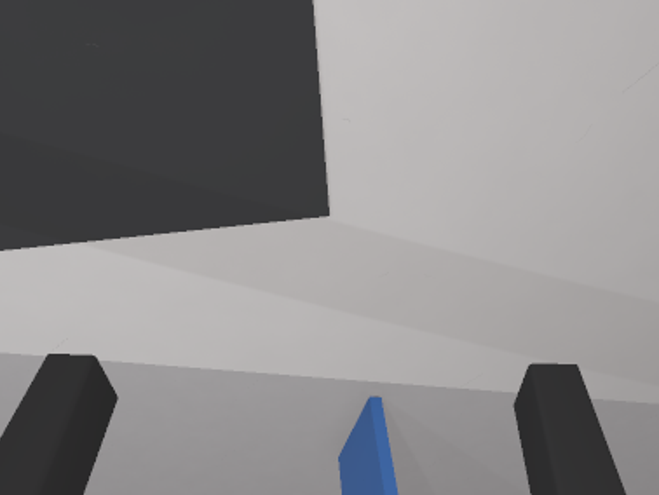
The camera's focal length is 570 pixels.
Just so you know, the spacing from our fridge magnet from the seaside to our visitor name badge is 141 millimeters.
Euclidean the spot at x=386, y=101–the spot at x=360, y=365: 283 millimeters
